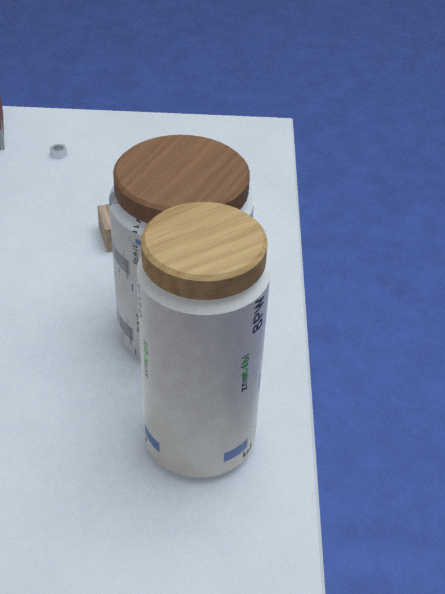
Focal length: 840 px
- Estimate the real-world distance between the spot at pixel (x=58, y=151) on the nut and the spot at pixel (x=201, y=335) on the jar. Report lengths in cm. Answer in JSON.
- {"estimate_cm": 36.3}
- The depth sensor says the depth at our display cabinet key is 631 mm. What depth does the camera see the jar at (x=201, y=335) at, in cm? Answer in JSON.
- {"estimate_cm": 39.1}
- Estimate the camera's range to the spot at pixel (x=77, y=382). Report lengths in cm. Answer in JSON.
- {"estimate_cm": 52.1}
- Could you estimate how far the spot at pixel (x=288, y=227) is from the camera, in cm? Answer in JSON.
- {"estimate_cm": 64.6}
